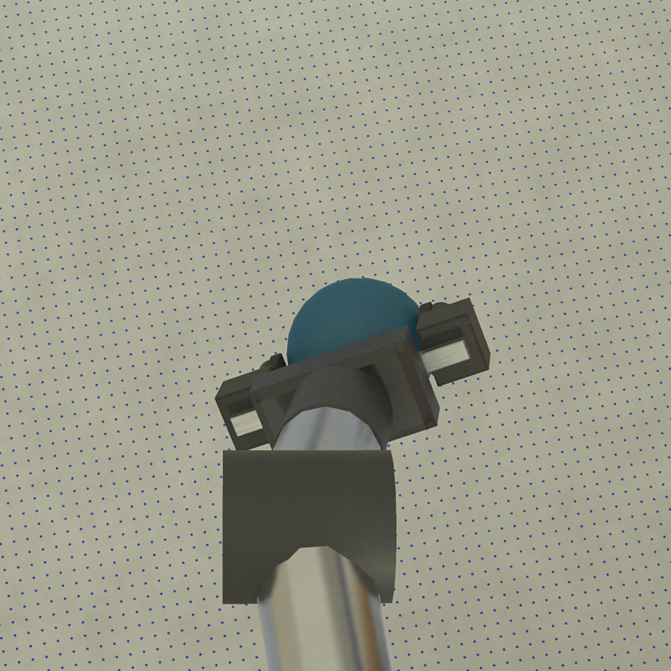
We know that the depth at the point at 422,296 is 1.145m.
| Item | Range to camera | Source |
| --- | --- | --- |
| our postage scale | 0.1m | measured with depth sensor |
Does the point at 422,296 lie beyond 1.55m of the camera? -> Nope.
